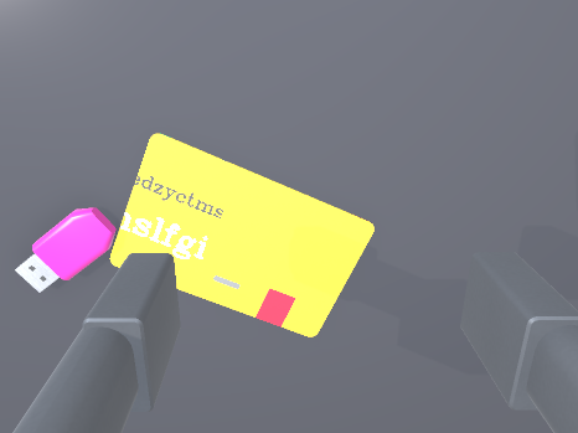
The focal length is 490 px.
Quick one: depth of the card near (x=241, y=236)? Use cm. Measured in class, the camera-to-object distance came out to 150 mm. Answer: 15 cm
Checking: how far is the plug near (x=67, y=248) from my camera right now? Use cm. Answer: 14.3 cm
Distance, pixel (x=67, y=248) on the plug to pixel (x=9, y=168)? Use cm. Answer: 2.8 cm
